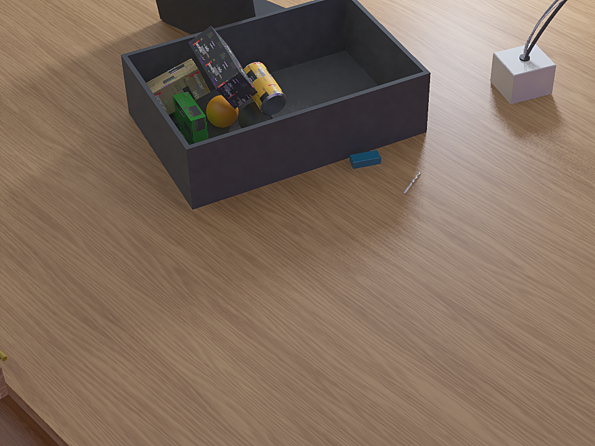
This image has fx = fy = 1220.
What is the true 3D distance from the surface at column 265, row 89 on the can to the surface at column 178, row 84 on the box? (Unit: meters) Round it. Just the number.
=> 0.2
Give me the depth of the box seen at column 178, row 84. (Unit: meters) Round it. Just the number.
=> 2.8
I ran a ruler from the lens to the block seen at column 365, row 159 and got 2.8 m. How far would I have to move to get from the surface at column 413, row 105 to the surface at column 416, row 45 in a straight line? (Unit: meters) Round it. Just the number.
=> 0.4
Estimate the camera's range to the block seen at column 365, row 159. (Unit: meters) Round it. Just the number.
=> 2.8
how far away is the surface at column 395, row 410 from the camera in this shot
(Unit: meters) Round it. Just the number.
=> 2.3
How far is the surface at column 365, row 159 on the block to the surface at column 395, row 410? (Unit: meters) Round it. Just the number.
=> 0.7
